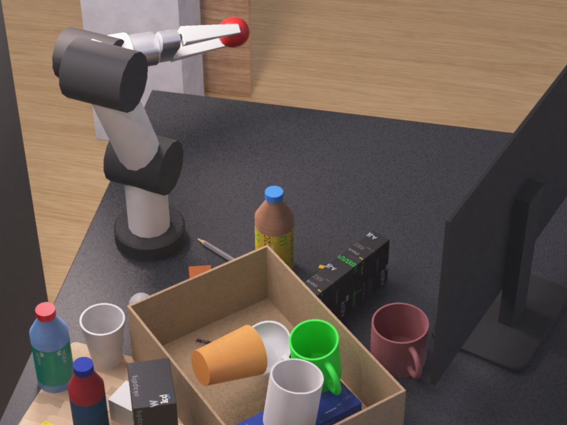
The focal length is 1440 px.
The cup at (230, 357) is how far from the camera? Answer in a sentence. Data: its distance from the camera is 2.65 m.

I'll go with the given 2.65 m.

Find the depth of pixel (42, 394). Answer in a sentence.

It's 2.8 m away.

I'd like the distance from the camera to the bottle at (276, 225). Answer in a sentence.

That's 2.94 m.

